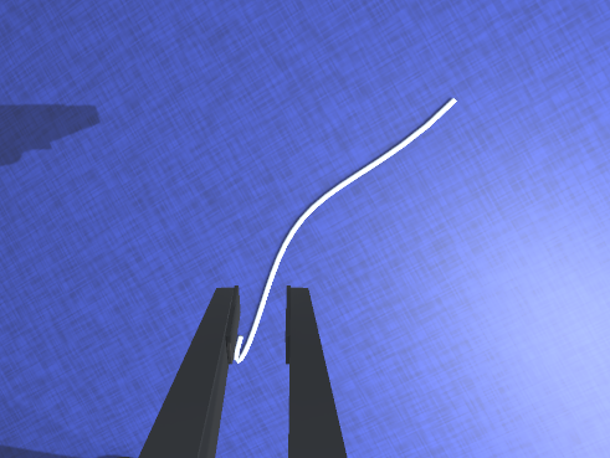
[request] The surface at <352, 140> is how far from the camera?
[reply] Approx. 40 centimetres
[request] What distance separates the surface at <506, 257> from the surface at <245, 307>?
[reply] Approx. 22.7 centimetres
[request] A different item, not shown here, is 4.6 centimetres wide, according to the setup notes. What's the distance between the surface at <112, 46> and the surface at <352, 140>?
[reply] Approx. 23.3 centimetres
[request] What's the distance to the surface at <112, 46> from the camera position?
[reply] Approx. 41.8 centimetres
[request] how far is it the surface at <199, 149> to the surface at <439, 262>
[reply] Approx. 23 centimetres
